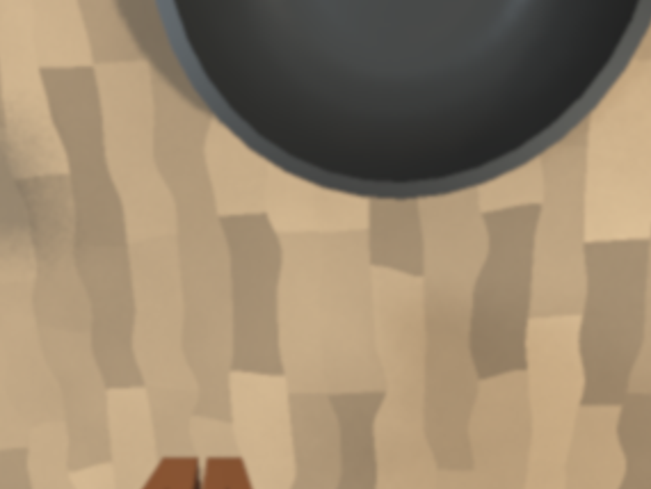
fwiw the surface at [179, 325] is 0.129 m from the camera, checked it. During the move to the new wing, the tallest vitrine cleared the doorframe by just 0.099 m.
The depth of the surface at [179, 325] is 0.129 m.
